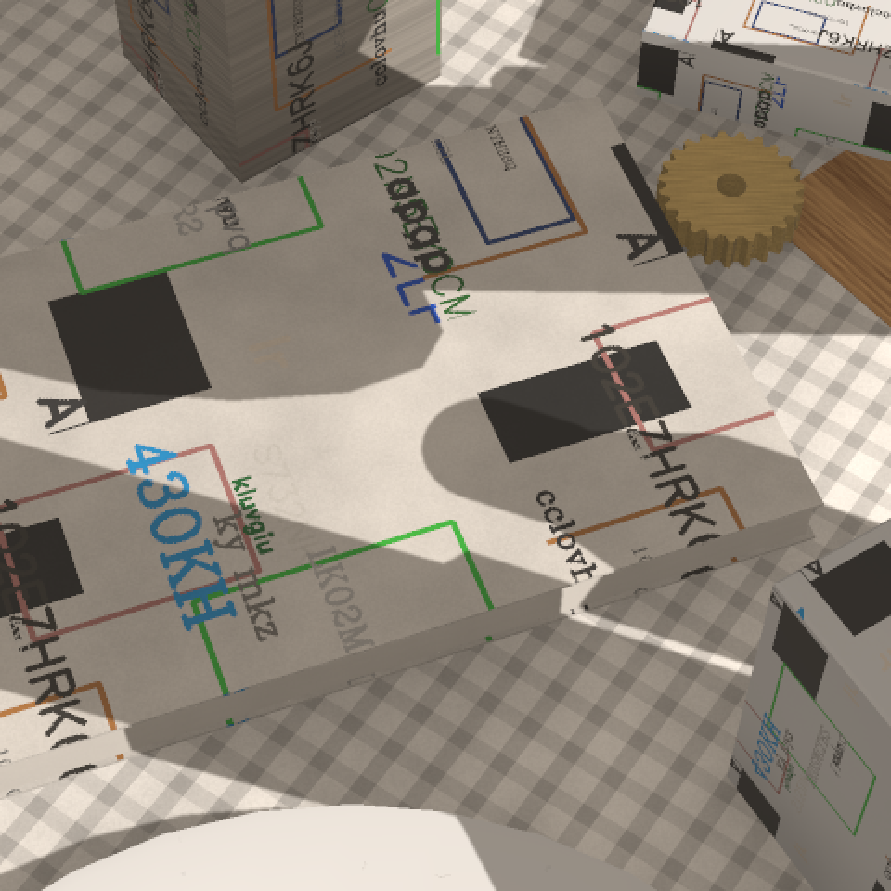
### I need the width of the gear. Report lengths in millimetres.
~41mm.

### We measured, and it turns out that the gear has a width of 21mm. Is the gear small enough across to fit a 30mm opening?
Yes.

